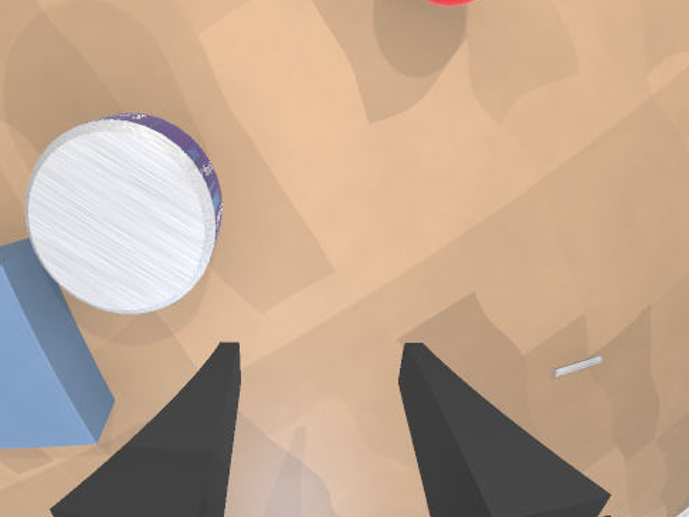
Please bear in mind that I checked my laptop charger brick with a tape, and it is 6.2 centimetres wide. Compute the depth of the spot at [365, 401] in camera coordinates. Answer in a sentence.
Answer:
The camera depth at the spot at [365, 401] is 26.3 centimetres.
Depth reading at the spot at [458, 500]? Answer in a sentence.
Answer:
The spot at [458, 500] is at a depth of 8 centimetres.
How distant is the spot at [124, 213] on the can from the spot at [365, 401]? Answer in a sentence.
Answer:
Measured in 3D, the distance from the spot at [124, 213] on the can to the spot at [365, 401] is 17.2 centimetres.
